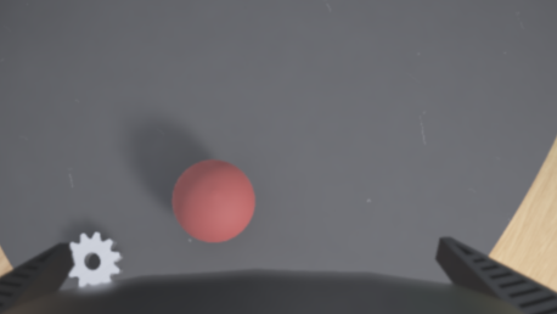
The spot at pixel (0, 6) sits 28.6 cm from the camera.
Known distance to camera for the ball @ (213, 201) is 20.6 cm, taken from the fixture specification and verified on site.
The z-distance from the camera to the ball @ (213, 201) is 20.6 cm.
